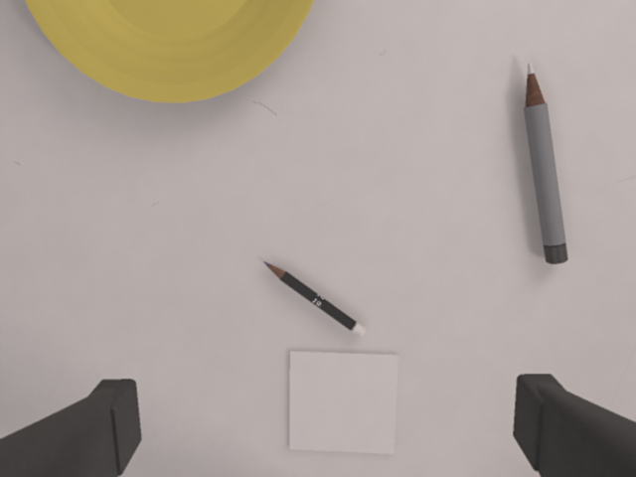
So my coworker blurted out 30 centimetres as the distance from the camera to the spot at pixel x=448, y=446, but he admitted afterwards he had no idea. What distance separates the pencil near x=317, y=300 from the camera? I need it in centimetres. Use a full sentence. The pencil near x=317, y=300 sits 37.4 centimetres from the camera.
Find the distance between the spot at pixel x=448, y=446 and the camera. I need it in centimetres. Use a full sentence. The range from the camera to the spot at pixel x=448, y=446 is 39.6 centimetres.
